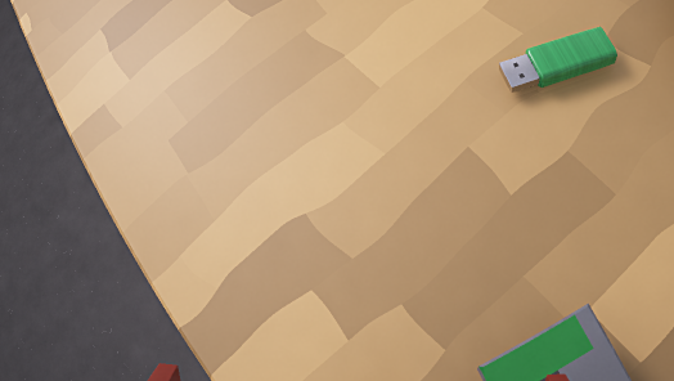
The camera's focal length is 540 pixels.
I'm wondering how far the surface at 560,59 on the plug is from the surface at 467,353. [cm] 11.2 cm.
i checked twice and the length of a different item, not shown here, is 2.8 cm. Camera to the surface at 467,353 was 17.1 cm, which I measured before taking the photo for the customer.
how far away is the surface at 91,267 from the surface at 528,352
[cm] 121.8 cm.
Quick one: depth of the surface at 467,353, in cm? 17.1 cm.
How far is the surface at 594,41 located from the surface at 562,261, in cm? 8.8 cm.
